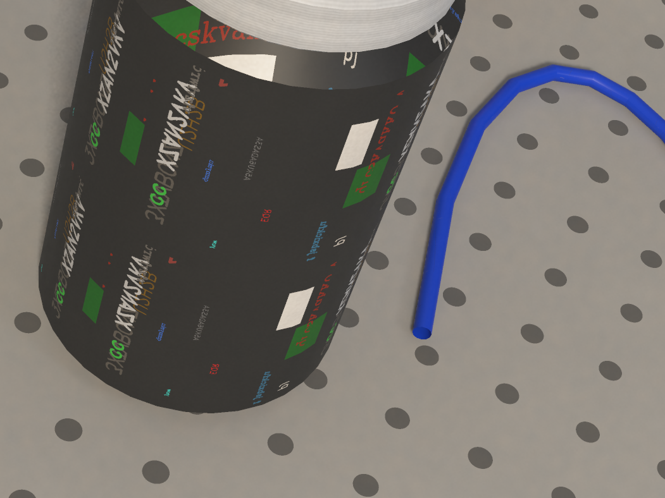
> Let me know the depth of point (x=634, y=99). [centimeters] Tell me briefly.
The depth is 54 cm.
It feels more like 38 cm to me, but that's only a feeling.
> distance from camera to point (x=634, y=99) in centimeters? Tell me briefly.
The depth is 54 cm.
